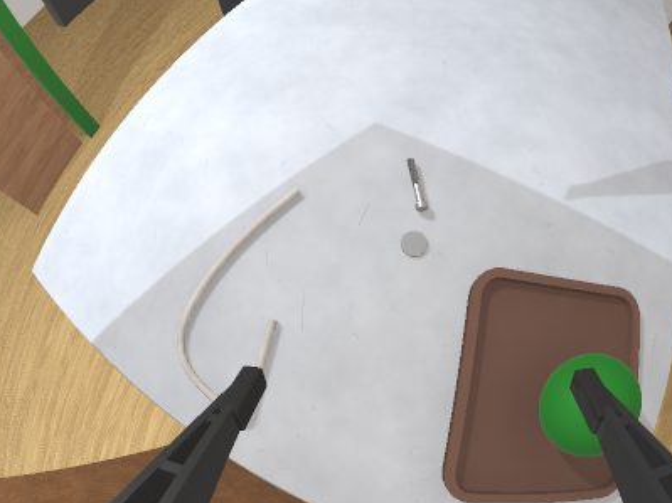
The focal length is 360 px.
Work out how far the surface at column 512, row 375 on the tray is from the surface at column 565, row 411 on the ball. Approximately 5.7 centimeters
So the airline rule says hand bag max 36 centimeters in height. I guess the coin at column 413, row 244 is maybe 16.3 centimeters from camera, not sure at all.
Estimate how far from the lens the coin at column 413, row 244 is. Approximately 24.7 centimeters
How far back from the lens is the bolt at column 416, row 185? Approximately 25.5 centimeters
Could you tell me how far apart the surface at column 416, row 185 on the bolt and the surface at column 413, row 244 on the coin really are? Approximately 4.5 centimeters
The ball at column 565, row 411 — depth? Approximately 15 centimeters
